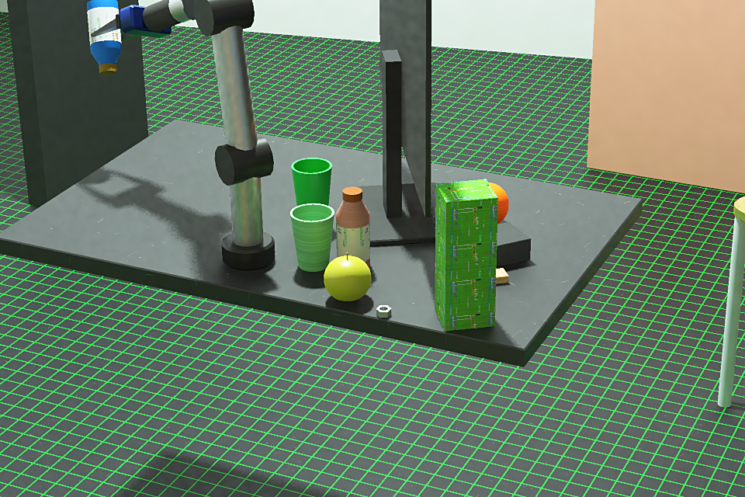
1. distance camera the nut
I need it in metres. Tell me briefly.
Maybe 2.45 metres.
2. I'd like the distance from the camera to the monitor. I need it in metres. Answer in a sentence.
The camera is 2.65 metres from the monitor.
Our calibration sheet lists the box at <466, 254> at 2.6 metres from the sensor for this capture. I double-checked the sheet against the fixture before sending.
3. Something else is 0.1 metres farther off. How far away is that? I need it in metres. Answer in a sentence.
That would be 2.7 metres.
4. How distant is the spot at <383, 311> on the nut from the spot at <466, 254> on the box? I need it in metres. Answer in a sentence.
I get 0.18 metres.
